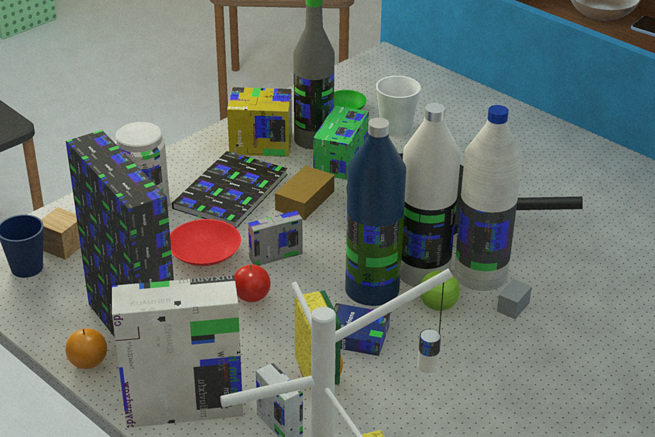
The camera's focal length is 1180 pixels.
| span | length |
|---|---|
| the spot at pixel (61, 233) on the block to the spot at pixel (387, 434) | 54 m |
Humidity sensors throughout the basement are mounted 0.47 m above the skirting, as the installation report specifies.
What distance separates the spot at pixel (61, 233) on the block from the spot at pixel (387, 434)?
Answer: I think there's been a mix-up: it looks like 0.65 m, not 54 m.
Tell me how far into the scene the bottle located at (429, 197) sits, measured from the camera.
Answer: 1.8 m
